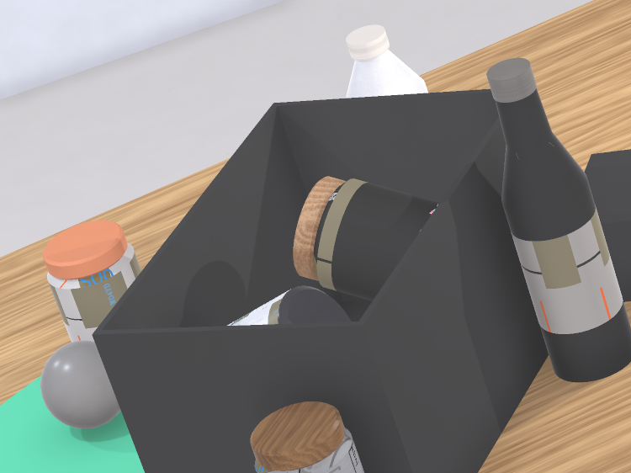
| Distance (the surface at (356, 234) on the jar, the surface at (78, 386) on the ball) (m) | 0.26 |
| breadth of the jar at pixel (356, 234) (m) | 0.08 |
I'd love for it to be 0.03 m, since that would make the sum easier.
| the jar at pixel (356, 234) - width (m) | 0.08 |
